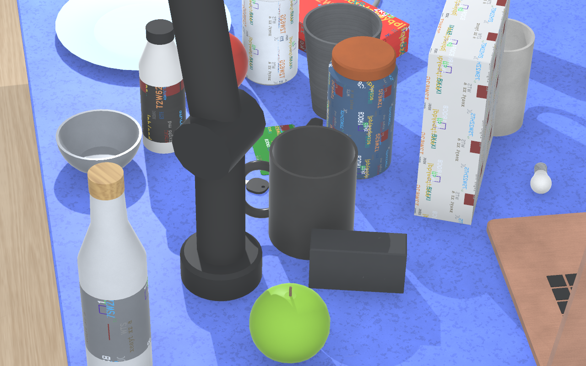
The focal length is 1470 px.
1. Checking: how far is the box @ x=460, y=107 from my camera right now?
Approx. 1.45 metres.
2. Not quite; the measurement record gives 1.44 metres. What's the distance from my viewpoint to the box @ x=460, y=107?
1.44 metres.
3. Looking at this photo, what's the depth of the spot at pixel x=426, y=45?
Approx. 1.79 metres.
